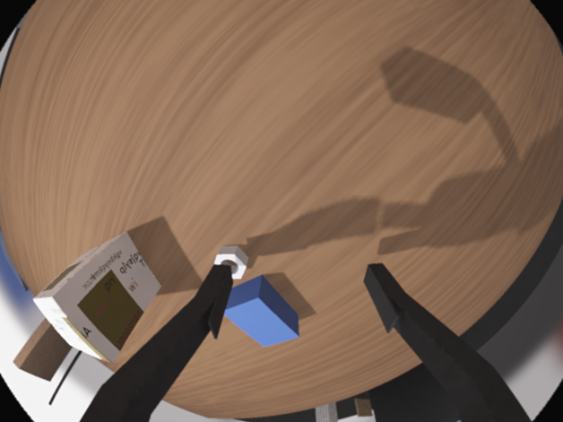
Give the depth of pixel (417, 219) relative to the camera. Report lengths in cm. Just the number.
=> 11.7
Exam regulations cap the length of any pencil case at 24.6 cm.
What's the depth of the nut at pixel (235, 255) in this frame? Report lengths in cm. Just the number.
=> 11.8
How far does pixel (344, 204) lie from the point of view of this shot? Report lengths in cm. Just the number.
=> 11.5
